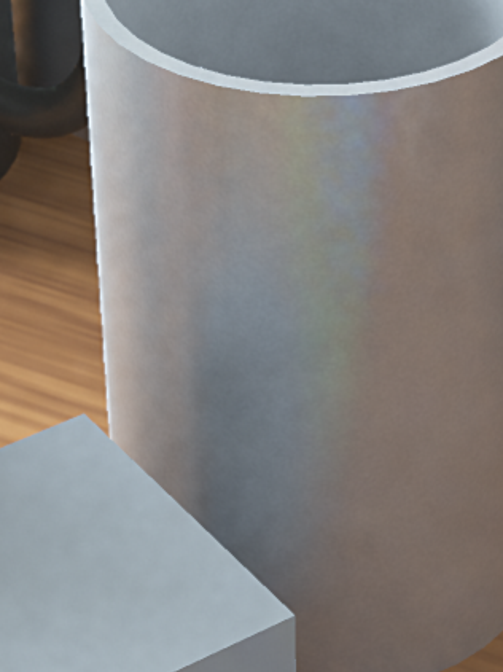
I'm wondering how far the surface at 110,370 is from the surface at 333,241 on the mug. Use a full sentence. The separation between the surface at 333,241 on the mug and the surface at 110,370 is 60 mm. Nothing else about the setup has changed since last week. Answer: The surface at 333,241 on the mug and the surface at 110,370 are 60 mm apart.
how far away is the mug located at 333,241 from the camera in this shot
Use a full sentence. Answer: The depth of the mug located at 333,241 is 420 mm.
